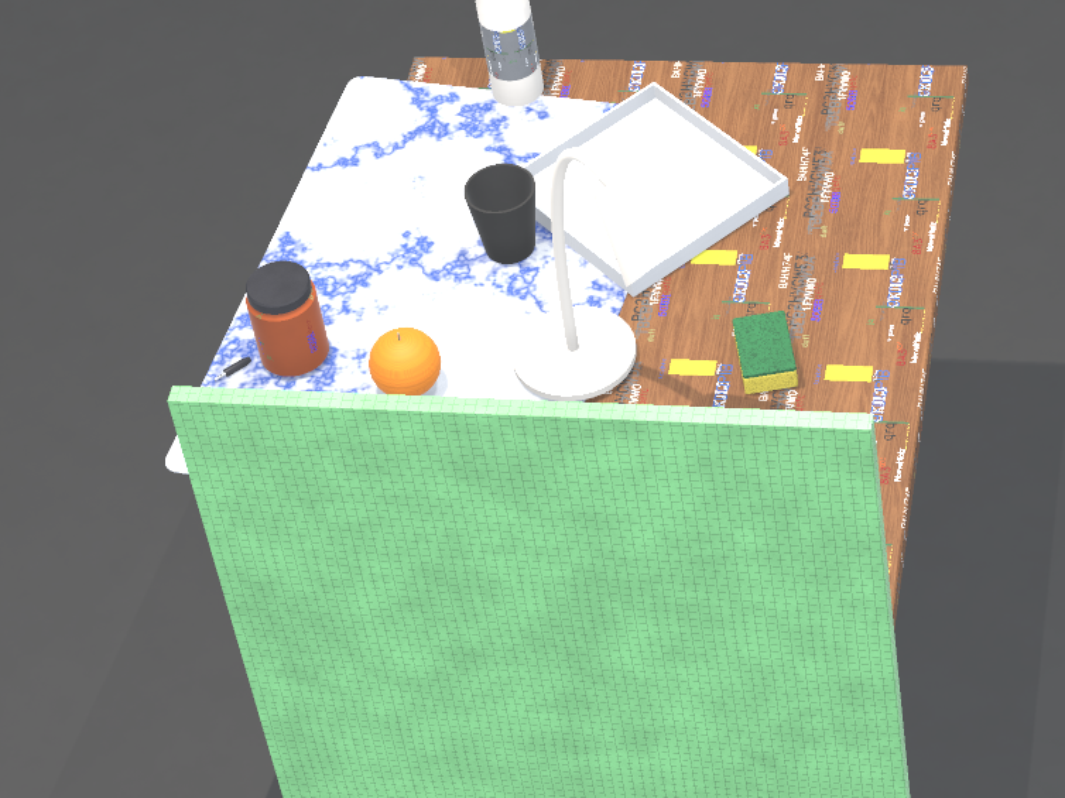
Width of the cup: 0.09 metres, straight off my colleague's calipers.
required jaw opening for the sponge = 0.07 metres.
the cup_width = 0.09 metres.
